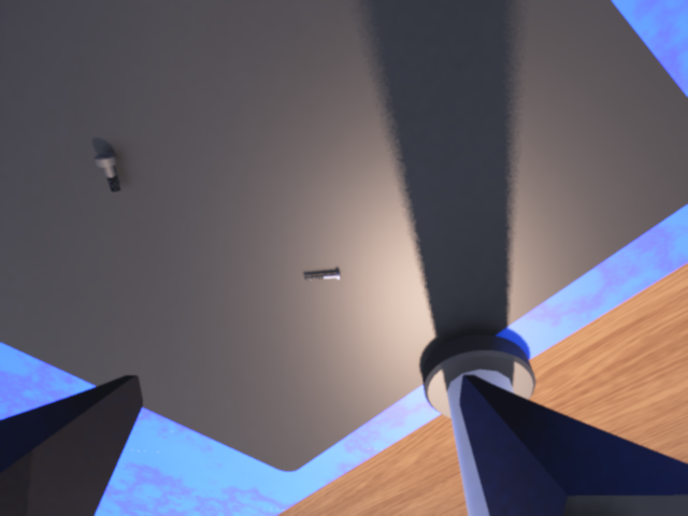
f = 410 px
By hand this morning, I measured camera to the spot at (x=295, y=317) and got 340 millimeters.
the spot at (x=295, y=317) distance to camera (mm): 340
